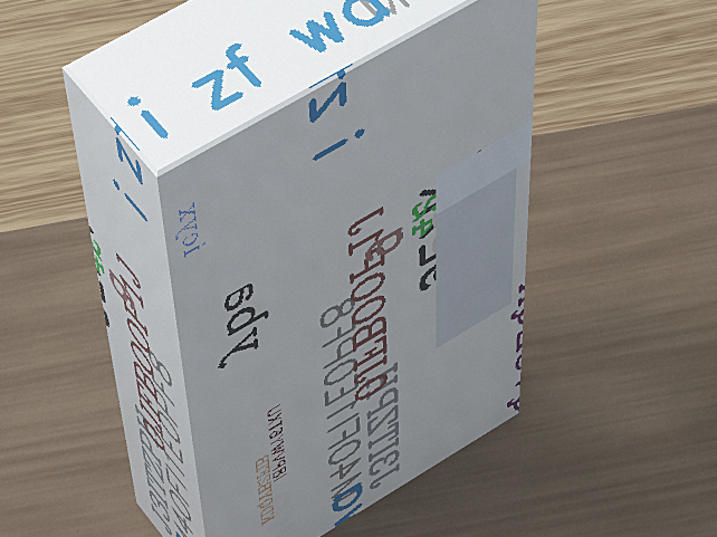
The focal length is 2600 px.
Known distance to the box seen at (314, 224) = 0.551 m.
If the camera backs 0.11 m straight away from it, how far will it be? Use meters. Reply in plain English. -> That comes to 0.661 m.
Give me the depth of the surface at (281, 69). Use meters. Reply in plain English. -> That's 0.52 m.
